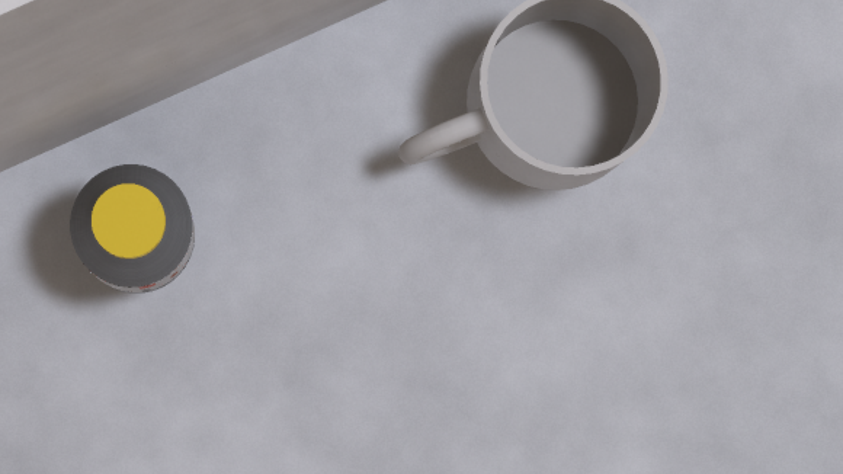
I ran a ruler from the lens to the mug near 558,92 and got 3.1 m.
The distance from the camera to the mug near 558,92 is 3.1 m.
